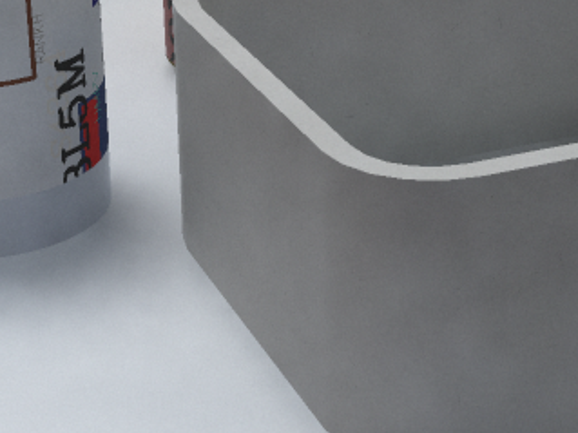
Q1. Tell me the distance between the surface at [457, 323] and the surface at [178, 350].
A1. 7.7cm

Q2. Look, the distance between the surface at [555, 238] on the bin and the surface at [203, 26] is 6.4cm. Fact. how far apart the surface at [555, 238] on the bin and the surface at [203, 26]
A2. 6.4cm

